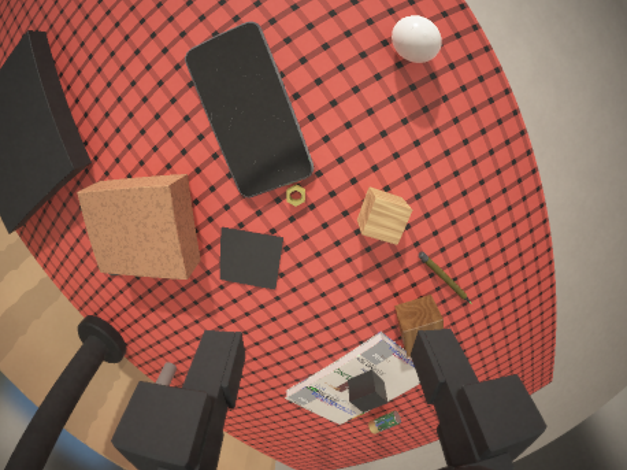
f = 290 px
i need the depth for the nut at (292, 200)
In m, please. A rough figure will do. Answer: 0.26
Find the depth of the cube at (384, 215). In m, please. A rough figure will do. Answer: 0.23
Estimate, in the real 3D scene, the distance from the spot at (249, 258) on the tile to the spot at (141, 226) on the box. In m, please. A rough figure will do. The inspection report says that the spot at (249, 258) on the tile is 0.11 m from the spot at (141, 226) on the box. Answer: 0.11
